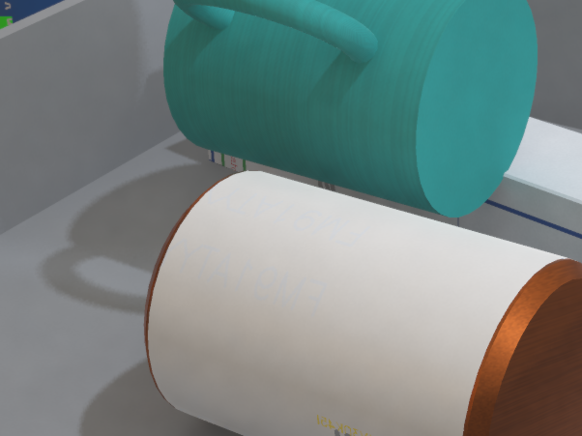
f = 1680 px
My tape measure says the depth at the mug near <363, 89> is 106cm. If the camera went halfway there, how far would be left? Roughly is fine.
That would be 53cm.
